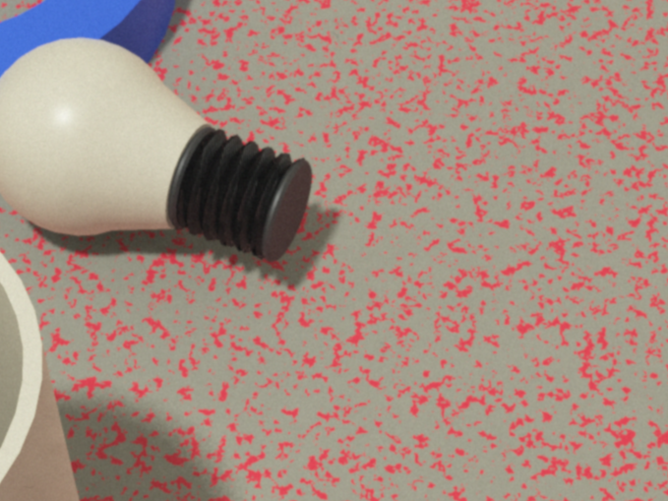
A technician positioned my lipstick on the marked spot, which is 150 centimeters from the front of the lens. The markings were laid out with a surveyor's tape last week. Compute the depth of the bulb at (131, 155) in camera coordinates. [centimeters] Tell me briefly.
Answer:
The bulb at (131, 155) sits about 39 centimeters away.
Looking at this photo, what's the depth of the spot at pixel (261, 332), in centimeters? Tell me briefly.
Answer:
It's about 40.7 centimeters away.
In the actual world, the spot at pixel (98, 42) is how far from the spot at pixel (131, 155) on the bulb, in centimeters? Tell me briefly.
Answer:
Close to 3.2 centimeters.
